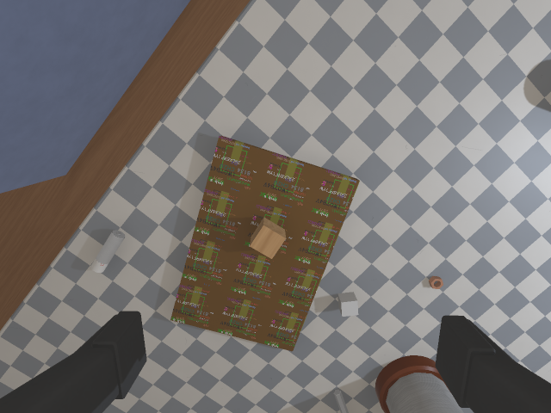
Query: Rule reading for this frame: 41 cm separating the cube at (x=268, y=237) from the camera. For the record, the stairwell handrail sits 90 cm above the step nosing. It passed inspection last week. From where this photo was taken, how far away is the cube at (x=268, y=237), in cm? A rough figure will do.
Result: 41 cm
